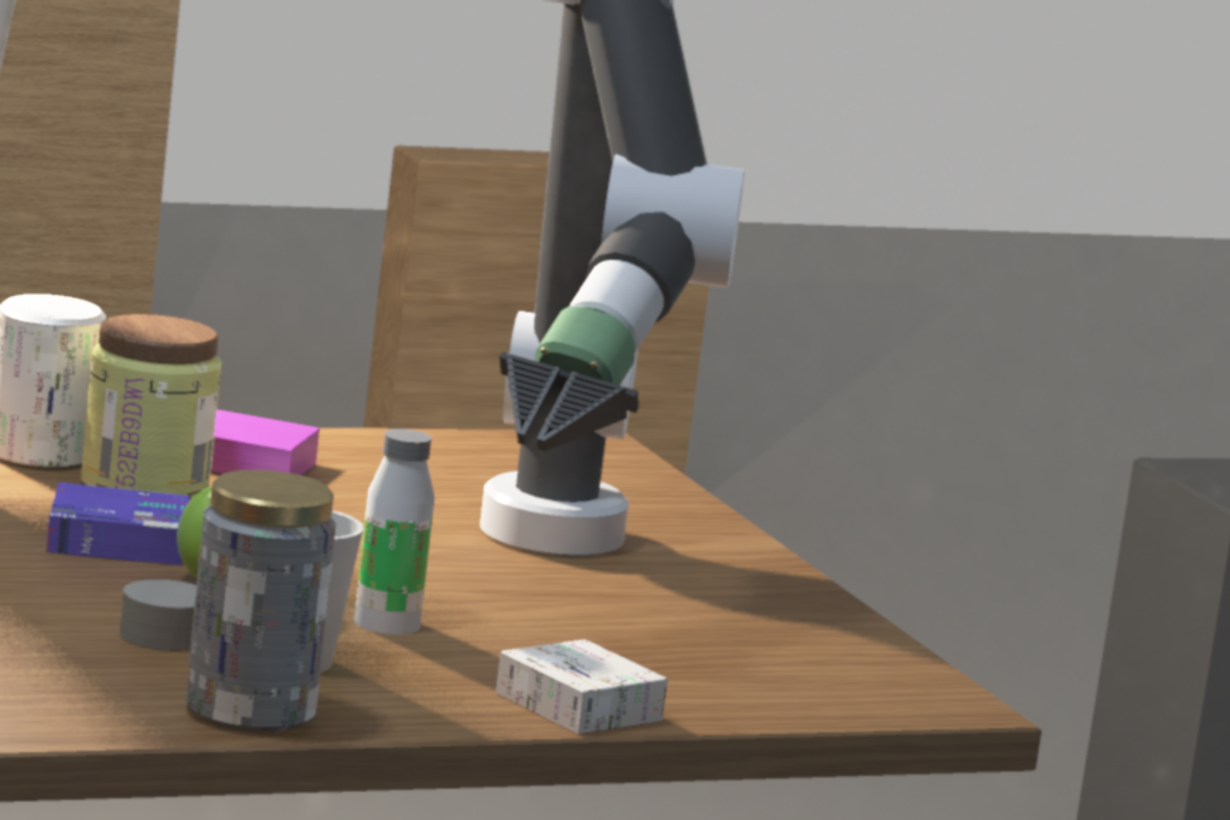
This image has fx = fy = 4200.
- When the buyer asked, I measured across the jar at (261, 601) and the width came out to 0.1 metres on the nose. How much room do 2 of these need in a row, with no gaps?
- 0.2 metres
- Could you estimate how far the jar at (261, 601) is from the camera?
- roughly 3.19 metres
